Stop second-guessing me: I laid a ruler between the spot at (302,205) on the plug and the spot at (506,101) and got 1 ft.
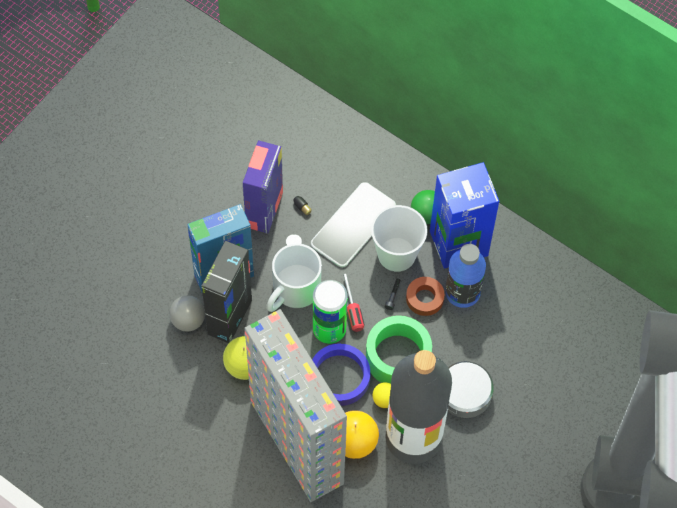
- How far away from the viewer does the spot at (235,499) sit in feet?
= 6.7
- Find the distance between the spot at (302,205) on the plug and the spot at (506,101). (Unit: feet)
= 1
